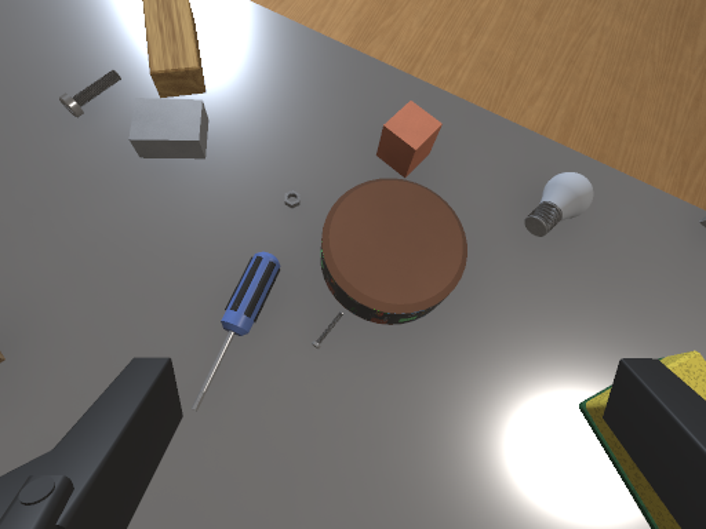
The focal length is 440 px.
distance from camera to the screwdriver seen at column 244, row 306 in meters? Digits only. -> 0.245
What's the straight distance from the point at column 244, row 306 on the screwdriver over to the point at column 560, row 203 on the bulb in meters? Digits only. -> 0.206
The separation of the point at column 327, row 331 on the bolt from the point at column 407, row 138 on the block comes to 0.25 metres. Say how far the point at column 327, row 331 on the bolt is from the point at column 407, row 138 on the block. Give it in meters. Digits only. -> 0.25
